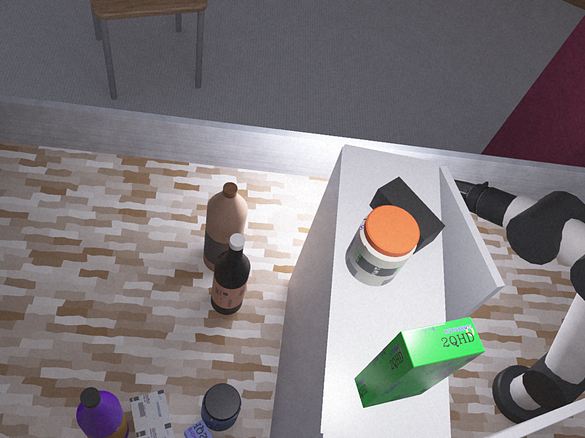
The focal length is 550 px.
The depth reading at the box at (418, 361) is 56 centimeters.
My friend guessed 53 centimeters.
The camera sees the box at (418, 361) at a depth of 56 centimeters.
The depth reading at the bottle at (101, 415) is 94 centimeters.
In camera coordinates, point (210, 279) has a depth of 135 centimeters.
